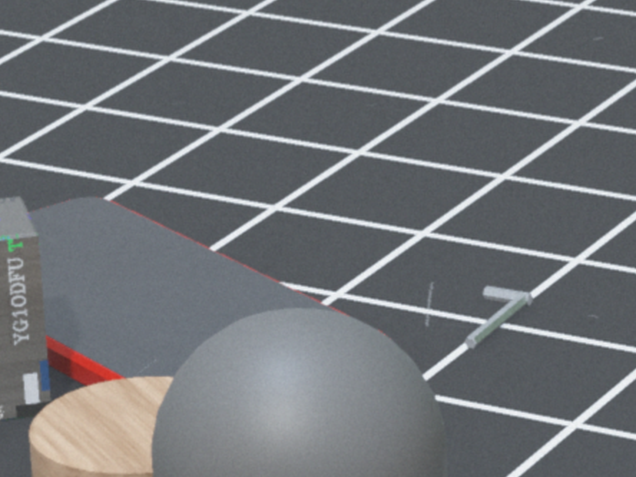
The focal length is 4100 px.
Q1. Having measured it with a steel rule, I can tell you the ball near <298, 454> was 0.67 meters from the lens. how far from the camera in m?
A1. That's 0.67 meters.

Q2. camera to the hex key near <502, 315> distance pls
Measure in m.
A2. That's 0.806 meters.

